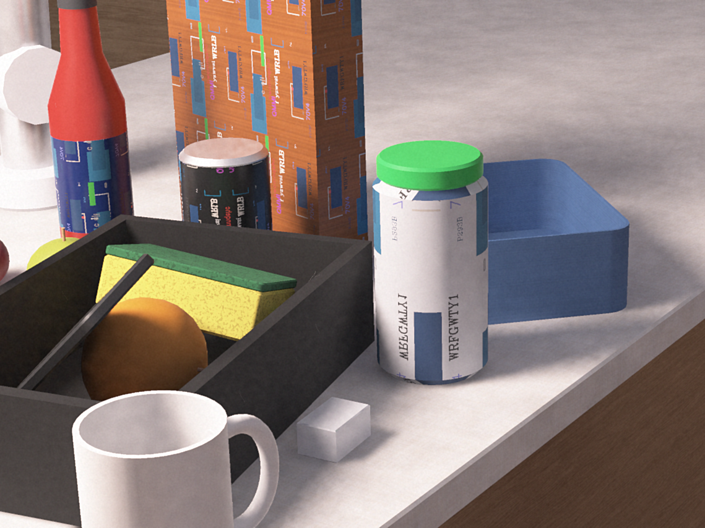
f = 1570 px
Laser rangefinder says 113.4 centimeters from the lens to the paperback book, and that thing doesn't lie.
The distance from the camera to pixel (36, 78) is 139.3 centimeters.
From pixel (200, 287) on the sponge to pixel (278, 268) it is 11.8 centimeters.
